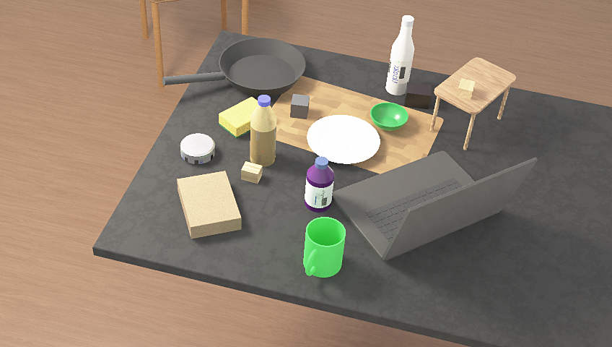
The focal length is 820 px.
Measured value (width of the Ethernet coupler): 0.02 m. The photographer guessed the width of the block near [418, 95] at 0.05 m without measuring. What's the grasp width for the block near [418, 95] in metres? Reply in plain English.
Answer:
I'd put it at 0.07 m.
